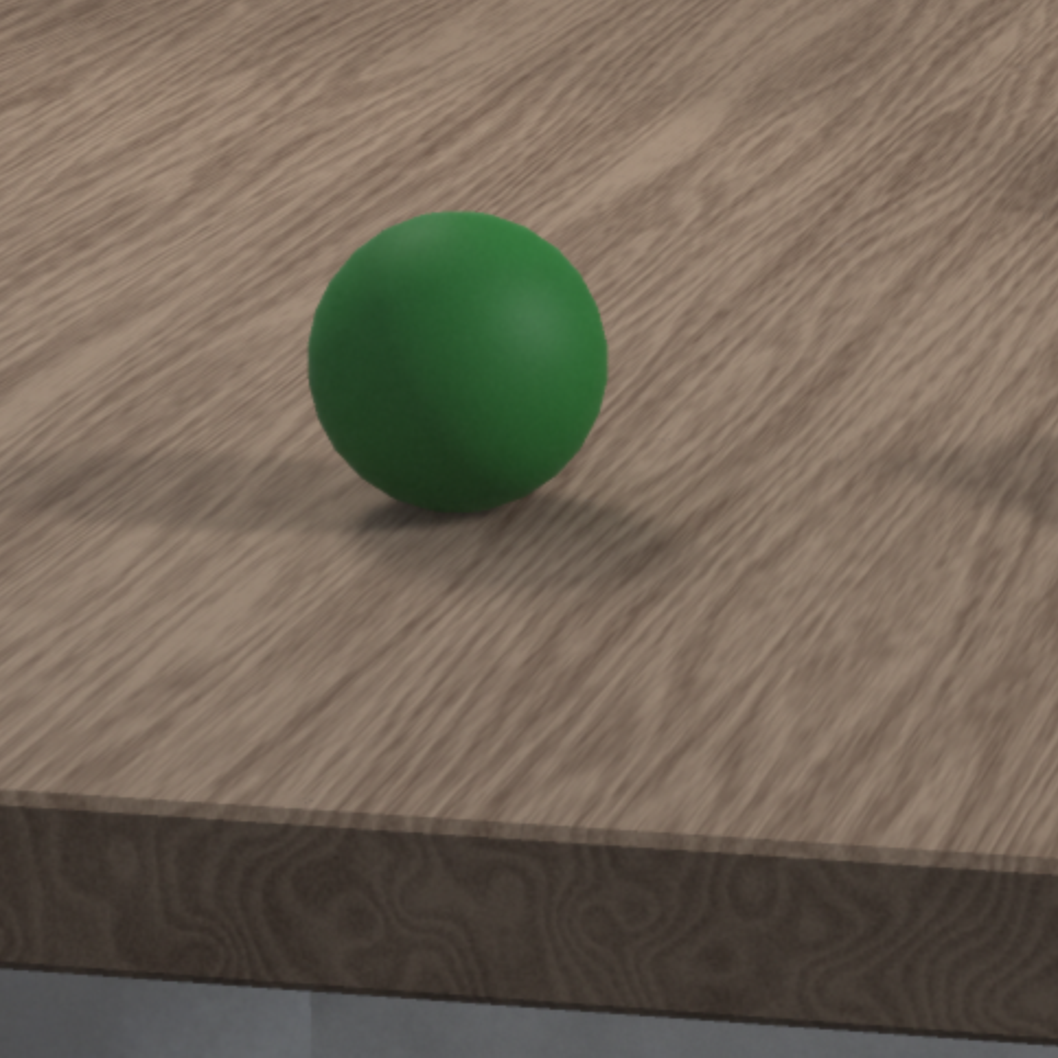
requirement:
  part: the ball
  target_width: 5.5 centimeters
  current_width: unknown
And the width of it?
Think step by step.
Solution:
Depth: about 105.1 cm
Edge pixels: (309, 361), (605, 361)
Size in the image = 605 - 309 = 296 px
Focal length: about 5640 px
True size = depth * size in the image / focal length = 105.1 * 296 / 5640 = 5.5 cm
